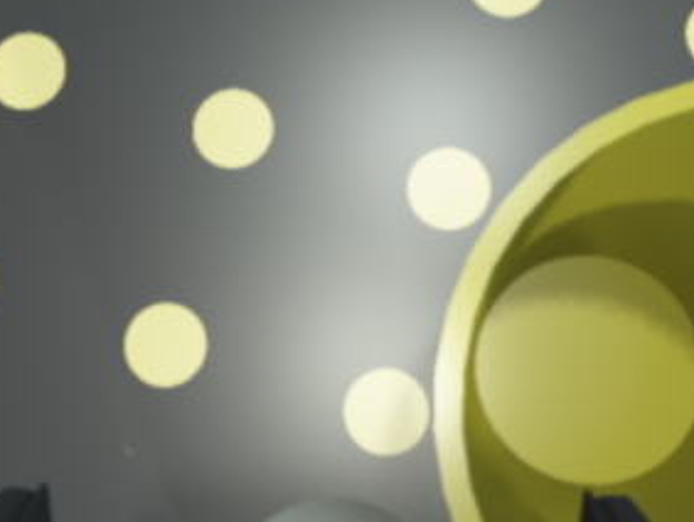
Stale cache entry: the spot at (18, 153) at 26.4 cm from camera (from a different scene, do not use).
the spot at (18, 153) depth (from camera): 19.9 cm
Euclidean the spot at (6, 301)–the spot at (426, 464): 10.3 cm
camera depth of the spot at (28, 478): 19.3 cm
